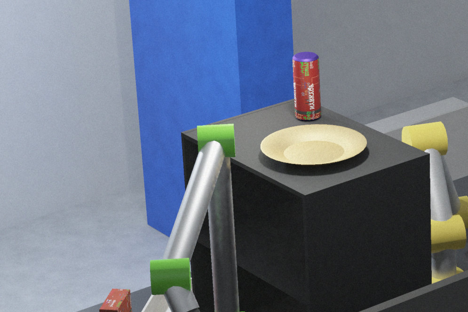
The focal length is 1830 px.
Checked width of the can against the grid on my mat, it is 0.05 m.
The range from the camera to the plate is 3.5 m.
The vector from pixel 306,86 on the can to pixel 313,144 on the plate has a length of 0.15 m.
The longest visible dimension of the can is 0.14 m.
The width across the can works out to 0.05 m.
